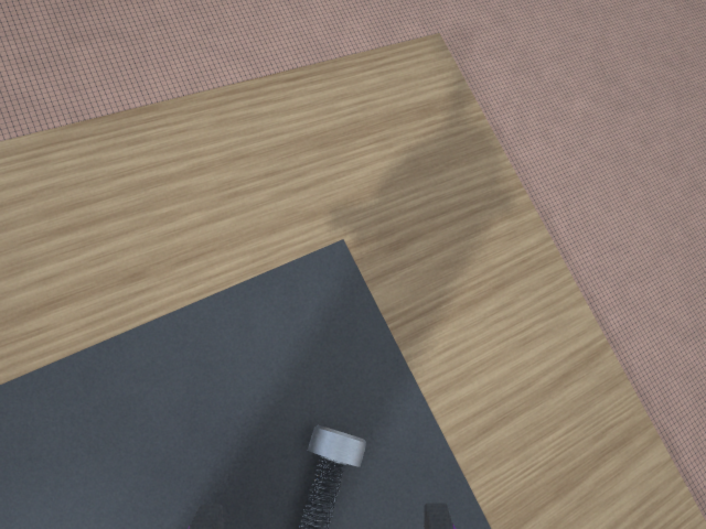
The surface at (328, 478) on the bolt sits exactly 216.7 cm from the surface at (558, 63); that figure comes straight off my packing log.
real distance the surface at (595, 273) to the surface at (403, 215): 157.6 cm
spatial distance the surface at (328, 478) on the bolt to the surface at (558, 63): 216.7 cm
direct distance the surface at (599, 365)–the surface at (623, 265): 156.9 cm
